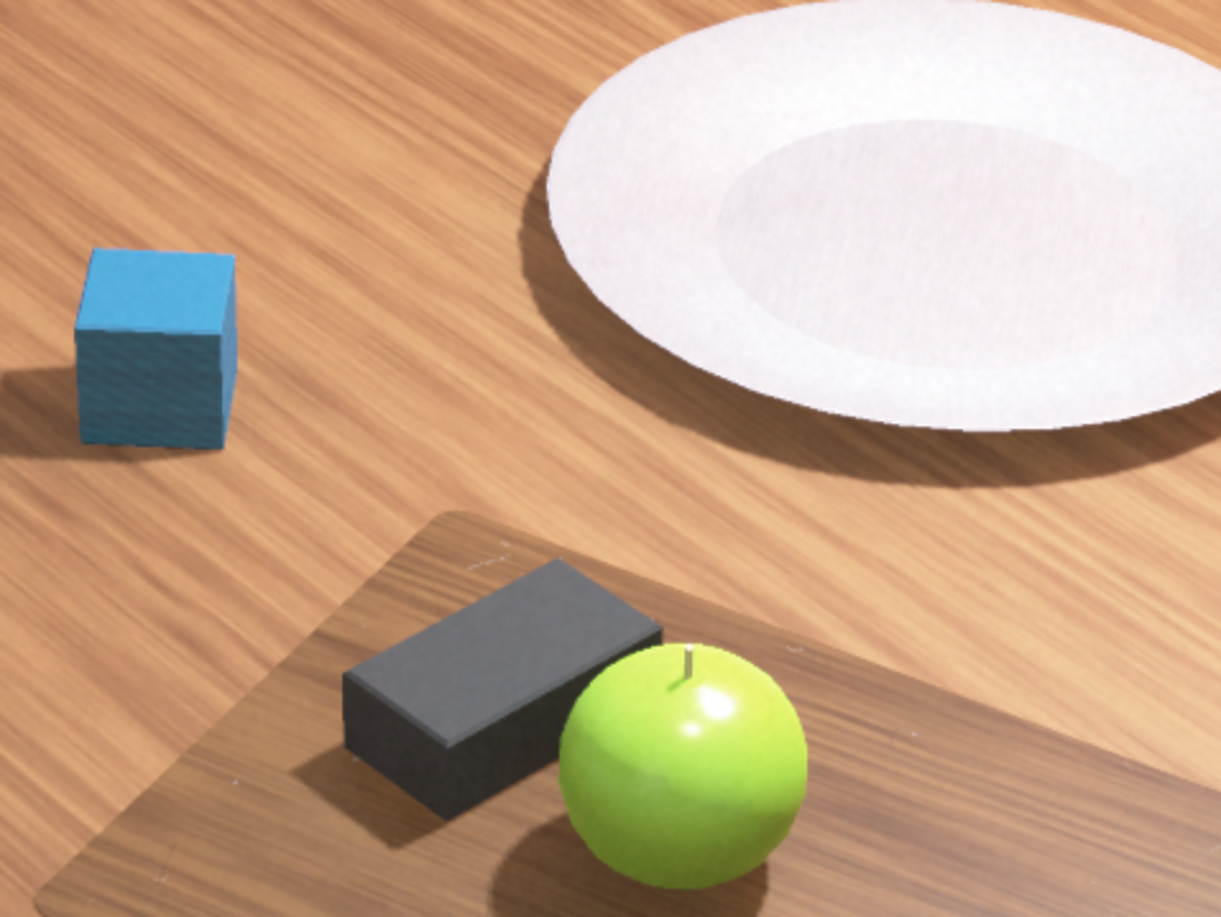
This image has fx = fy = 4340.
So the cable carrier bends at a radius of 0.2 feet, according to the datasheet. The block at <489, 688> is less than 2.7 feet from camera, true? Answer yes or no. No
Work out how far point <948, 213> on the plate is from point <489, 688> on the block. 1.1 feet
